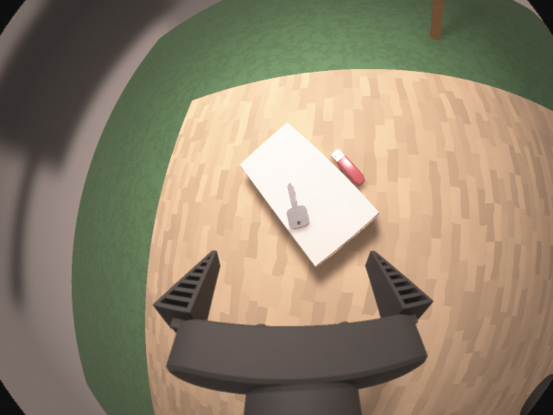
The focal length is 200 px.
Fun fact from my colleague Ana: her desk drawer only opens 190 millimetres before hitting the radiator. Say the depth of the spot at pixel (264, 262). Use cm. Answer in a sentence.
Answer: The z-distance from the camera to the spot at pixel (264, 262) is 23.4 centimeters.
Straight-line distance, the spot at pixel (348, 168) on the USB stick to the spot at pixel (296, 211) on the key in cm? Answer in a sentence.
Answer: The direct distance between the spot at pixel (348, 168) on the USB stick and the spot at pixel (296, 211) on the key works out to 7.7 centimeters.
